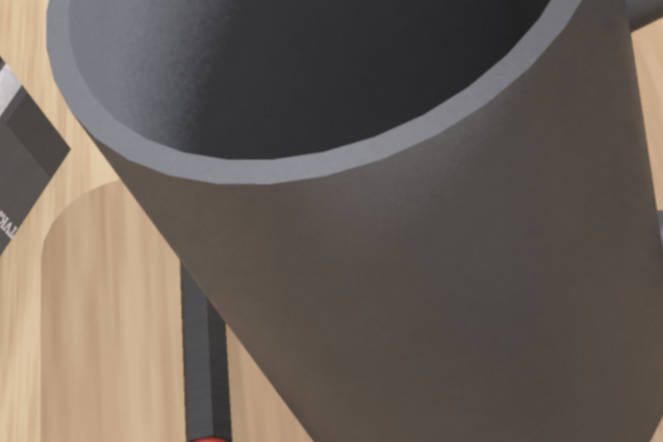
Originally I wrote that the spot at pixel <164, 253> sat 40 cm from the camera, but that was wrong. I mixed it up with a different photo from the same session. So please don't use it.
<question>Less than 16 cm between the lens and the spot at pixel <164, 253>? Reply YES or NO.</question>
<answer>NO</answer>
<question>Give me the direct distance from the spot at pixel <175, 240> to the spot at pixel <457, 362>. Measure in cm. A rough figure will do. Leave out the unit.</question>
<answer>4</answer>
